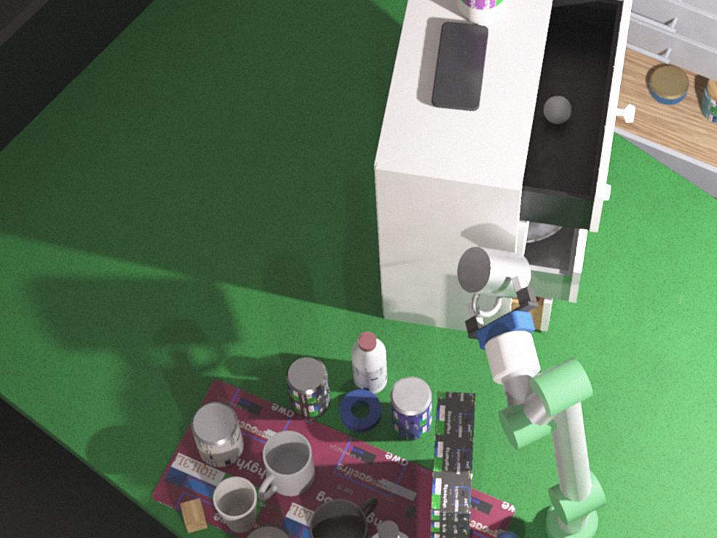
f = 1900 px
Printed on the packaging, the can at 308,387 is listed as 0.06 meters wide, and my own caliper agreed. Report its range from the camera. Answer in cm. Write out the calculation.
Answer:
True span ~ 6.0 cm (given)
Endpoints: (288, 391), (327, 384)
Span in pixels = sqrt((327 - 288)**2 + (391 - 384)**2) = 40 px
Depth = focal length * true span / span in pixels = 1900 * 6.0 / 40 = 285.0 cm
